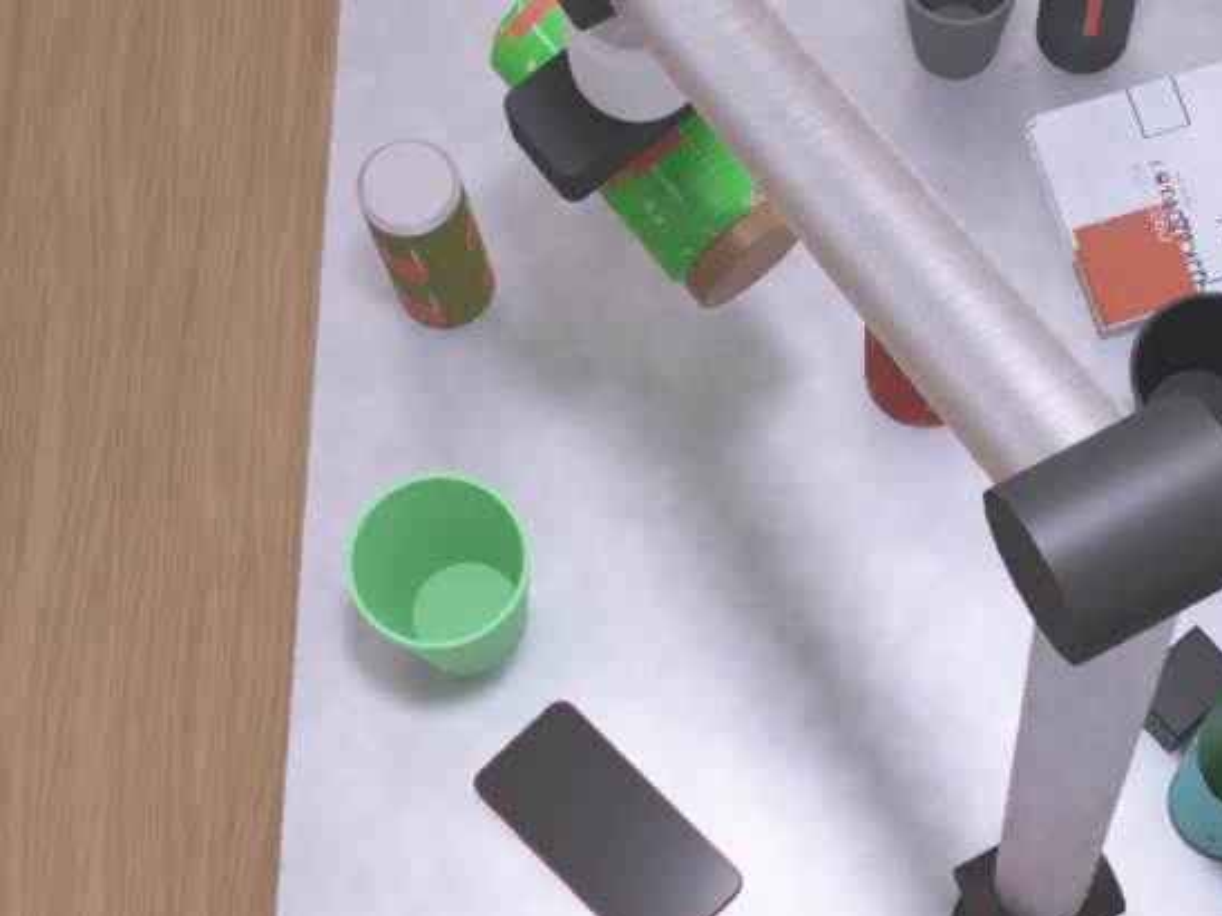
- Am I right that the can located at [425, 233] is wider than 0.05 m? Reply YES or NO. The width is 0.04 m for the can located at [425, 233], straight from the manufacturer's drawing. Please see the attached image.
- NO
